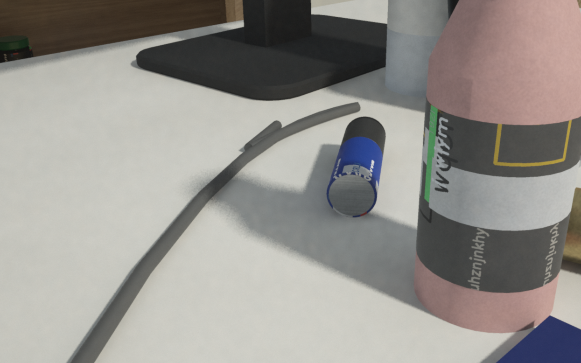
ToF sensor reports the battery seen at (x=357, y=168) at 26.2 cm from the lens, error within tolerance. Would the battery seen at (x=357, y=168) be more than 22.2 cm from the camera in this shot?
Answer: Yes.
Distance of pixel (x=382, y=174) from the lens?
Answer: 30.6 cm.
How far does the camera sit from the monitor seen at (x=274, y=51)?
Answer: 49.9 cm.
